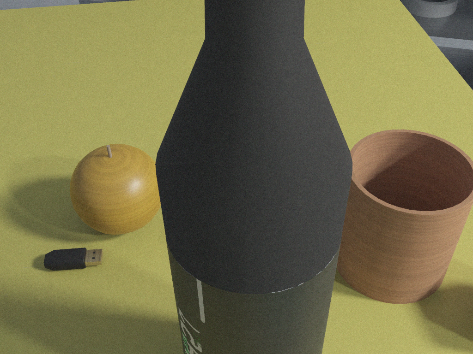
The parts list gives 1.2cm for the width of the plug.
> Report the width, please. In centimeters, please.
1.2cm.
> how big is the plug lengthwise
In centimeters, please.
3.2cm.
